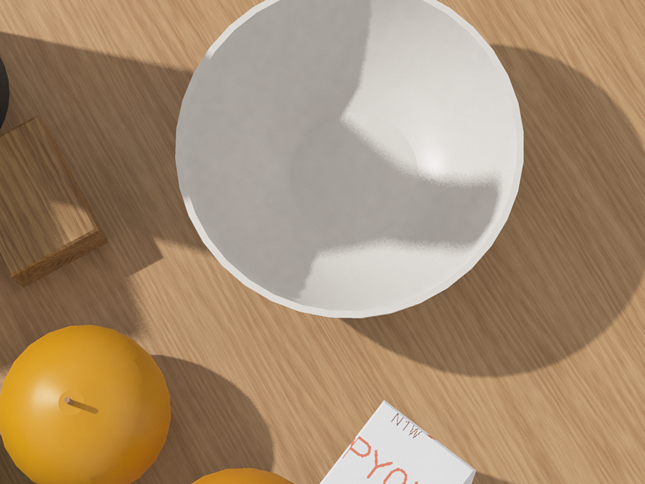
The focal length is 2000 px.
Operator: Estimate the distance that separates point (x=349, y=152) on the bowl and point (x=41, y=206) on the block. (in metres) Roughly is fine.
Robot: They're about 0.14m apart.
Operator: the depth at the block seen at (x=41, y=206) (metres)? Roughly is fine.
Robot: Approximately 0.9m.
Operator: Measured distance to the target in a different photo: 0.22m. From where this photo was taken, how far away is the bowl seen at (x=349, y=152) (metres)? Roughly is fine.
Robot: Roughly 0.93m from the viewpoint.
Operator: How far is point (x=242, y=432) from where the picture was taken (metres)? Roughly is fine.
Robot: Roughly 0.91m from the viewpoint.
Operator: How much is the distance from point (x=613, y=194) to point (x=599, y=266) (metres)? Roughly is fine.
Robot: Just about 0.03m.
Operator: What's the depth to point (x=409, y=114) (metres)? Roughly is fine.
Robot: 0.93m.
